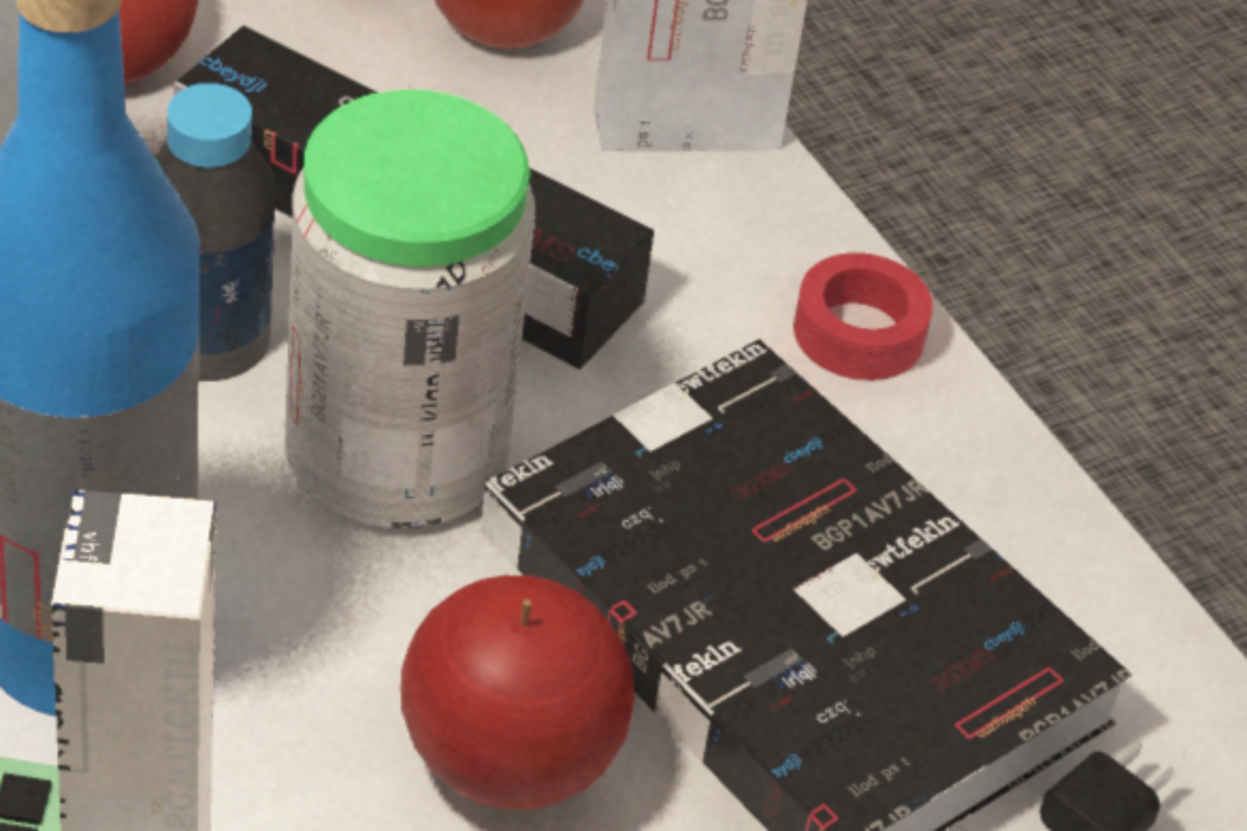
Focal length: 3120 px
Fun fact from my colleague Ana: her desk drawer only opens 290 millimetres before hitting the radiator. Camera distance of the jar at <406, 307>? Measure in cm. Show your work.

True size ≈ 7.9 cm
Opposite edges: (291, 304), (523, 313)
Apparent size = √((523 − 291)² + (313 − 304)²) = 232 px
Distance from the camera = focal length × true size ÷ apparent size = 3120 × 7.9 ÷ 232 = 106.2 cm
